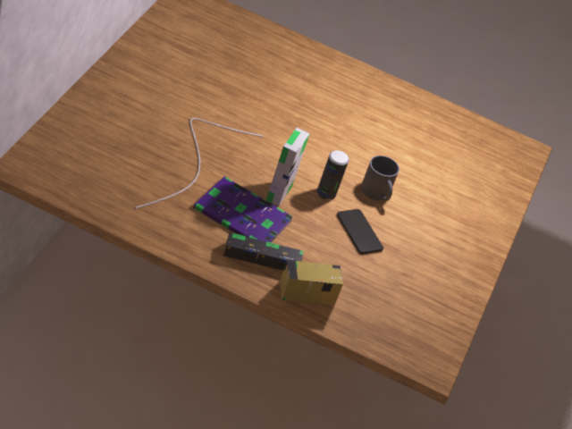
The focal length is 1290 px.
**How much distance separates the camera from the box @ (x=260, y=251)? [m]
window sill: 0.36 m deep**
3.11

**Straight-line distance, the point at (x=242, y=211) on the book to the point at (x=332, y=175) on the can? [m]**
0.25

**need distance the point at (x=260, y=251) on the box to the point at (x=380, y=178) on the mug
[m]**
0.43

